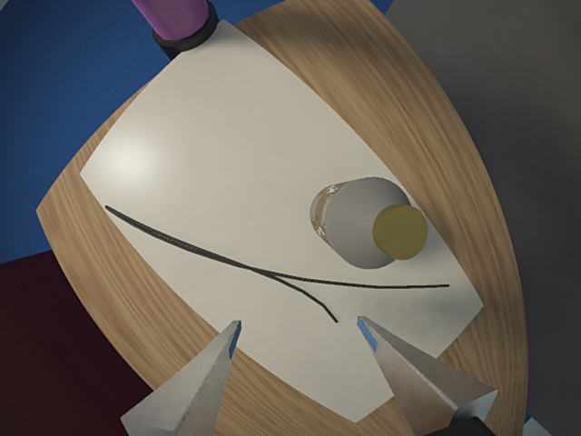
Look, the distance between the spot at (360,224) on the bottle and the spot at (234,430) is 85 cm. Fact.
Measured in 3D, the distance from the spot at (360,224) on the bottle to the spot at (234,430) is 85 cm.
